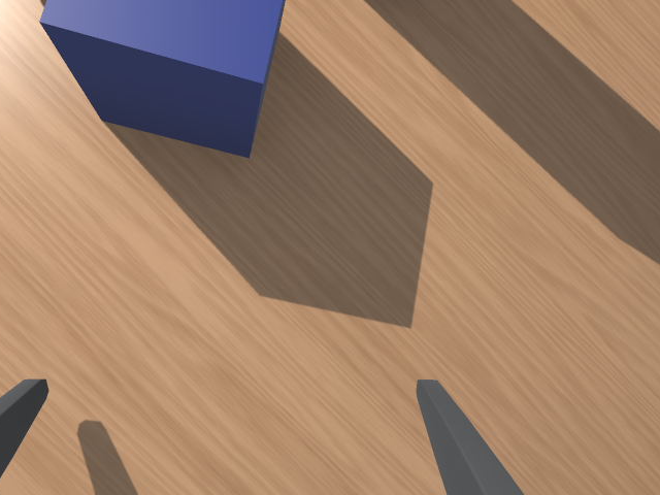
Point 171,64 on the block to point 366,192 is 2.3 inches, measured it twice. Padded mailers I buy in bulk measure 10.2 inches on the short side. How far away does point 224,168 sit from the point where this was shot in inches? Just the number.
4.1
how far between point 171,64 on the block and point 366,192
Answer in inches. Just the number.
2.3
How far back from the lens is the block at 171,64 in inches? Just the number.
2.8
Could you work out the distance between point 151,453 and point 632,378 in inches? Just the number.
4.9
